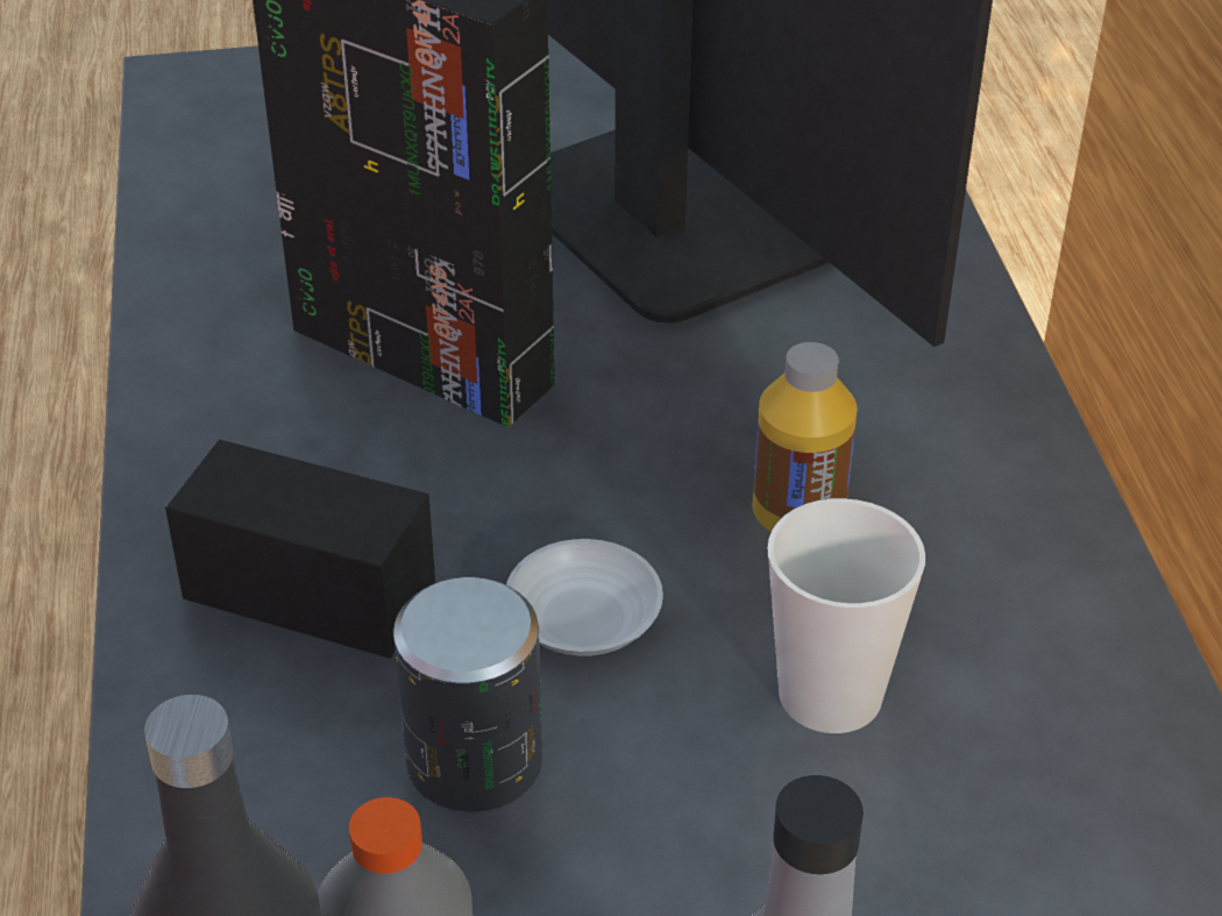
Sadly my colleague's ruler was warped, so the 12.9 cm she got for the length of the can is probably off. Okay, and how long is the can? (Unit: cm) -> 12.5 cm
